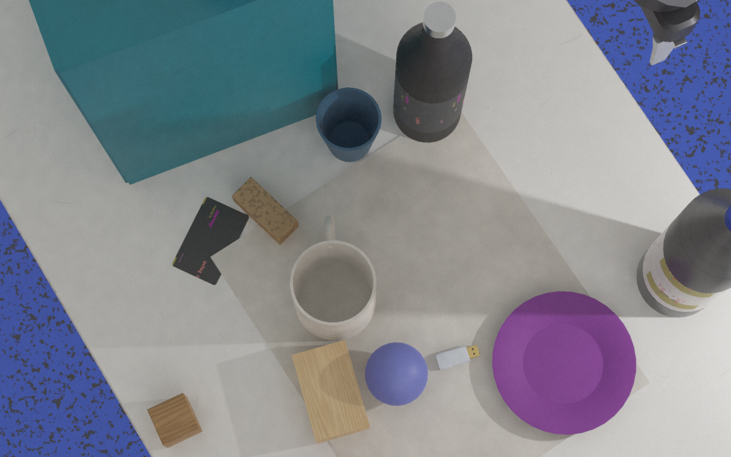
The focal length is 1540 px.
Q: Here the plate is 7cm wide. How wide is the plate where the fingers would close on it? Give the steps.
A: Real span = 7.0 cm (given)
There's nothing to calculate: the width is 7.0 cm.
